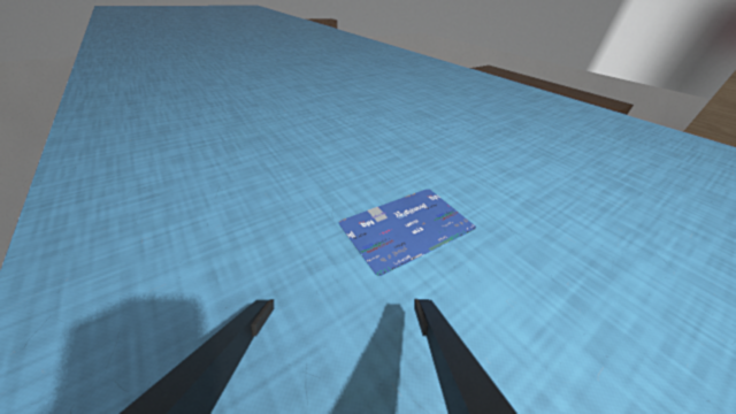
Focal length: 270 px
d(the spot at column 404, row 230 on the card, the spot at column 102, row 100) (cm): 42.3
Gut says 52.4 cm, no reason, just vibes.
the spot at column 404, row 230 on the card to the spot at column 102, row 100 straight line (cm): 42.3
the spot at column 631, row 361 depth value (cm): 13
